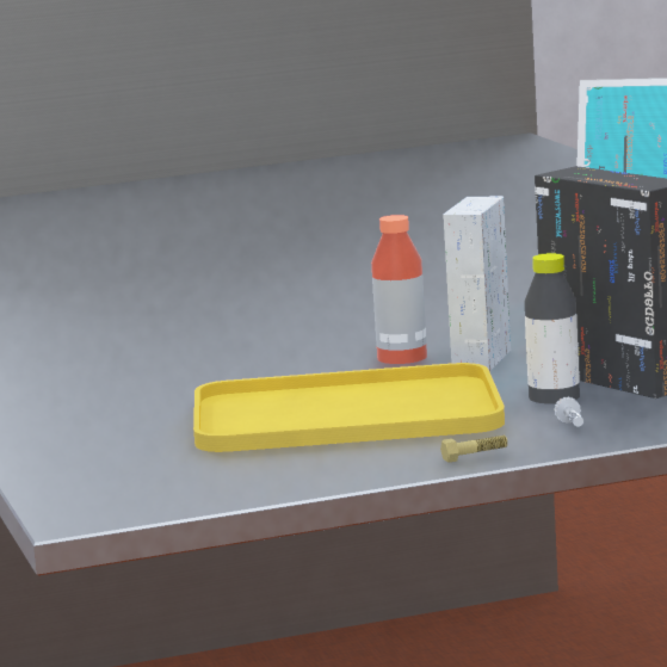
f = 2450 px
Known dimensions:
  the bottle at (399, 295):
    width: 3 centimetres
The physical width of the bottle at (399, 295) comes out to 3 centimetres.
